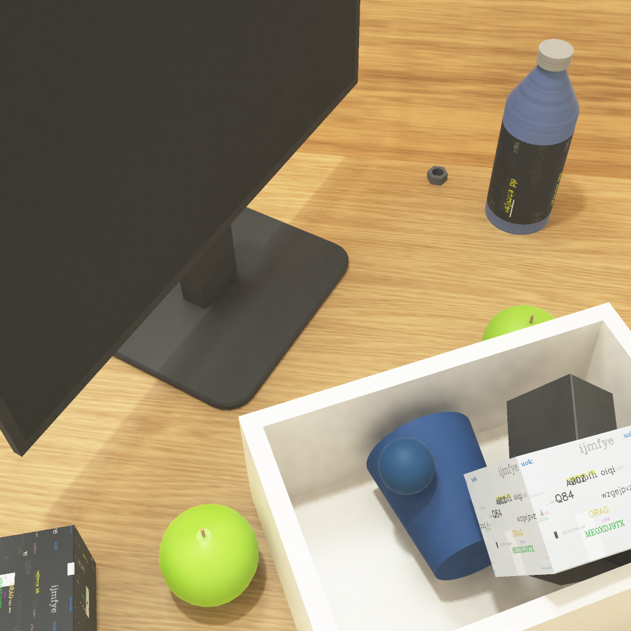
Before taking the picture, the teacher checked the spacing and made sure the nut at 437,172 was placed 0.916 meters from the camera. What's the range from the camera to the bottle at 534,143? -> approximately 0.769 meters
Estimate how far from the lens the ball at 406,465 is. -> approximately 0.567 meters
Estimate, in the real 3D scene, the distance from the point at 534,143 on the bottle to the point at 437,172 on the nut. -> approximately 0.162 meters
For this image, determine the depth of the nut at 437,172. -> 0.916 meters
